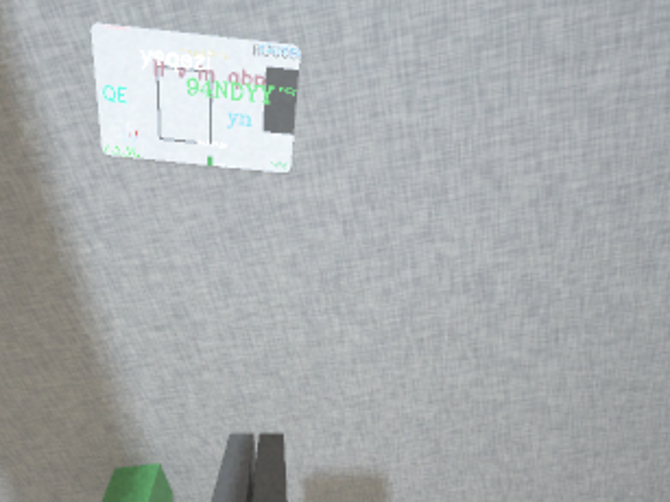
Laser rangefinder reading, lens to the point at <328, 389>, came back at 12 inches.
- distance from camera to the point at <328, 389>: 12 inches
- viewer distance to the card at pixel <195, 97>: 9 inches
